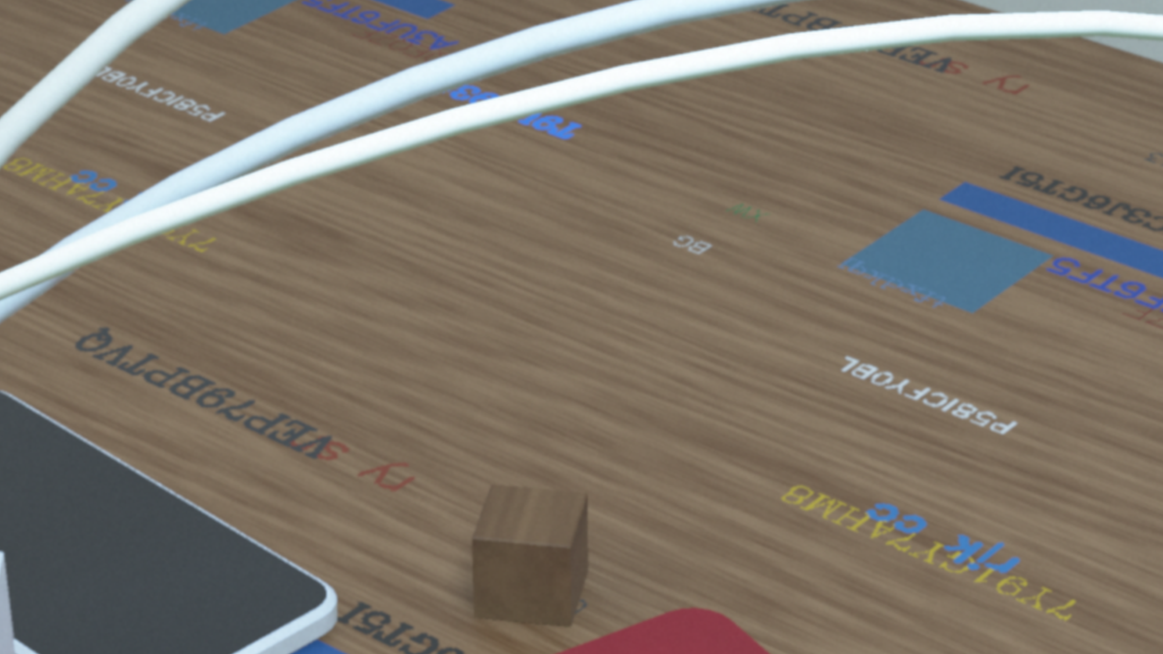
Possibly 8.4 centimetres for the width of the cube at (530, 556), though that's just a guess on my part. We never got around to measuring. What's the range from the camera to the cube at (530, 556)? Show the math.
Real size ≈ 2.8 cm
Edges: (473, 550), (586, 560)
Apparent size = sqrt((586 - 473)^2 + (560 - 550)^2) = 113 px
Focal length ≈ 3250 px
Distance = focal length * real size / apparent size = 3250 * 2.8 / 113 = 80.5 cm
